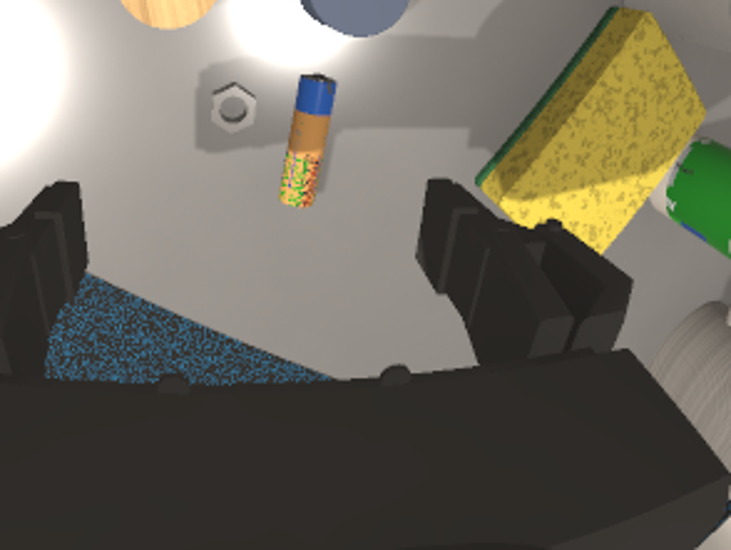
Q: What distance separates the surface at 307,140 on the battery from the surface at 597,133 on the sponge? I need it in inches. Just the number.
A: 4.9
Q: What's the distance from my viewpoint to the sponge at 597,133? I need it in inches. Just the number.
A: 8.6
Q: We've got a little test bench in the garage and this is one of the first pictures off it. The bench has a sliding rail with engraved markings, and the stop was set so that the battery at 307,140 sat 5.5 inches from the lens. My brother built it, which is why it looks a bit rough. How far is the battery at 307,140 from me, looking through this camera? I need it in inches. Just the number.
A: 5.5
